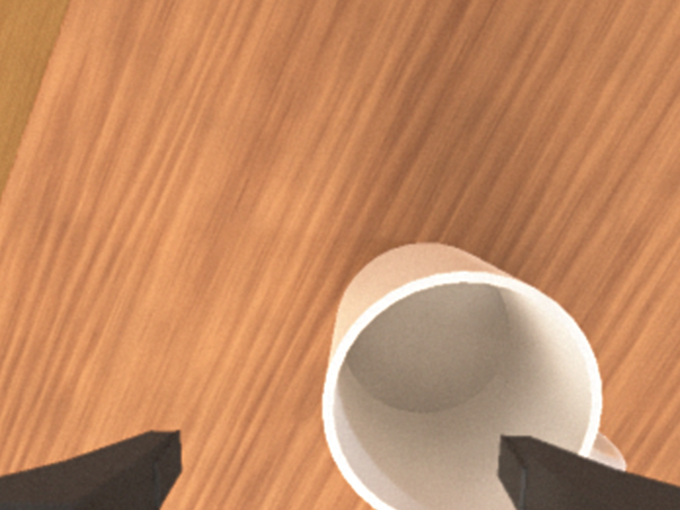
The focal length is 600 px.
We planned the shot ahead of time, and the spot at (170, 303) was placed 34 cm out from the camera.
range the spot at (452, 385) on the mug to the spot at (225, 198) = 16 cm.
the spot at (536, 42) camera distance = 32 cm.
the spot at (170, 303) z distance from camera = 34 cm.
